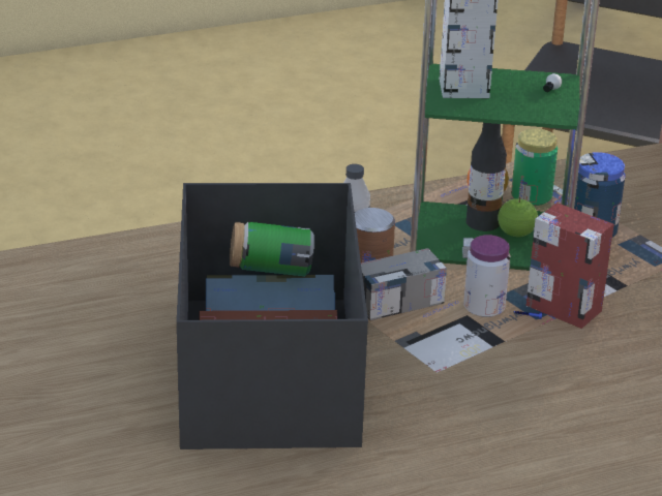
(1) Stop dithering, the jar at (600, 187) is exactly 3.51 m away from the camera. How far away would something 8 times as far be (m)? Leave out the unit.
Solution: 28.08
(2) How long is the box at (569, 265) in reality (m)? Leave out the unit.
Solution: 0.23
